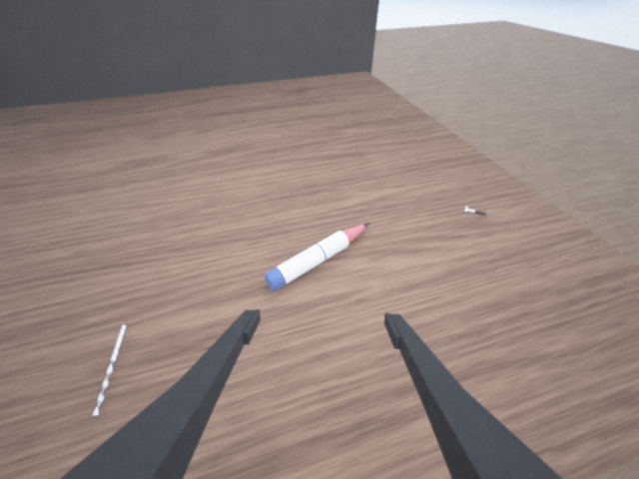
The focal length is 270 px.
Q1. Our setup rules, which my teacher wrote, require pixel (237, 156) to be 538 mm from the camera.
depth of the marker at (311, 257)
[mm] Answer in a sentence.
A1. The camera sees the marker at (311, 257) at a depth of 248 mm.

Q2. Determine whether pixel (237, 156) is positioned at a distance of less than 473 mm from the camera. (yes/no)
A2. Yes

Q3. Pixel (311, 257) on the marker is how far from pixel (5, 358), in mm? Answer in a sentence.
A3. Between pixel (311, 257) on the marker and pixel (5, 358), the distance is 243 mm.

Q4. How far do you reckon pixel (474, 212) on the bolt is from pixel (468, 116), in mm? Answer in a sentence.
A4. Going straight from pixel (474, 212) on the bolt to pixel (468, 116) covers 2030 mm.

